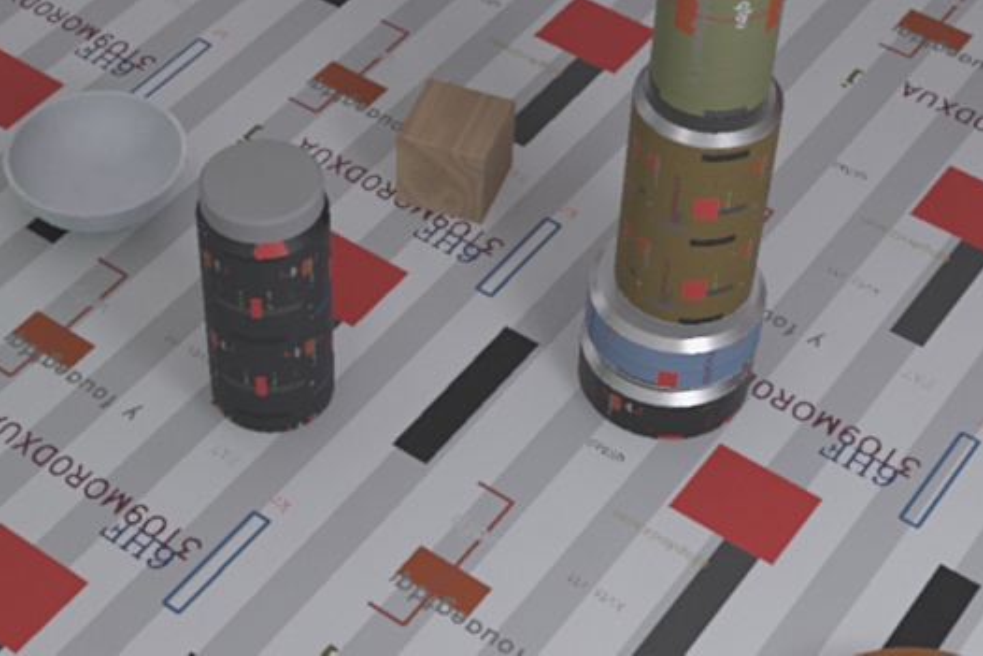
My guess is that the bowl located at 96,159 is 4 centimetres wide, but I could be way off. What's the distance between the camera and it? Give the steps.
Actual span ≈ 9.6 cm
Edge pixels: (4, 160), (185, 160)
Span in pixels = 185 − 4 = 181 px
Focal length ≈ 2150 px
Distance = focal length × actual span ÷ span in pixels = 2150 × 9.6 ÷ 181 = 114.0 cm
